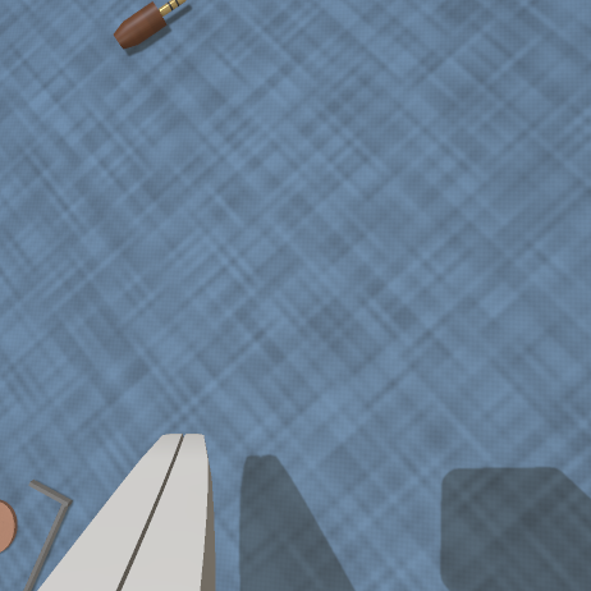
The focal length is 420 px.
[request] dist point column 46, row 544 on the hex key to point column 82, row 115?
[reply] 18.9 cm.
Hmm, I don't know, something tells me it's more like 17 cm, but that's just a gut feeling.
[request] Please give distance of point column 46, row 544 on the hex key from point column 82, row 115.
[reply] 18.9 cm.
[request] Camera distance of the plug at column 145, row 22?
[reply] 19.2 cm.
